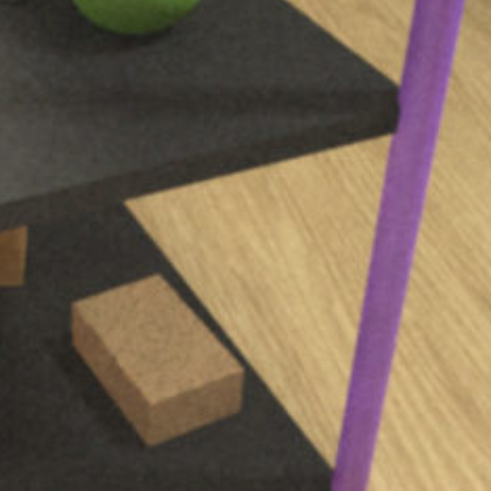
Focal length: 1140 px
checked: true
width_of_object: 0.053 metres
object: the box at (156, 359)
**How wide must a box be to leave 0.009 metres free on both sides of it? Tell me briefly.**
It works out to 0.071 metres.

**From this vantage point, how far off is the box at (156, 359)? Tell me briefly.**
The depth is 0.508 metres.

